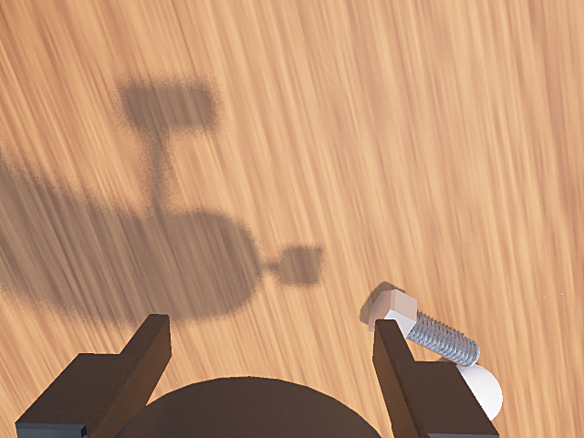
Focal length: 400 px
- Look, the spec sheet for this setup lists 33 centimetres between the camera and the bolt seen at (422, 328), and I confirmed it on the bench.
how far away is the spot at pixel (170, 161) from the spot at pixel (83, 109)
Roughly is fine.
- 8 centimetres.
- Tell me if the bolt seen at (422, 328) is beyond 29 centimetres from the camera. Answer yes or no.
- Yes.
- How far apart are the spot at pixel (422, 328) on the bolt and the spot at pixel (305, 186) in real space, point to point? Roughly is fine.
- 15 centimetres.
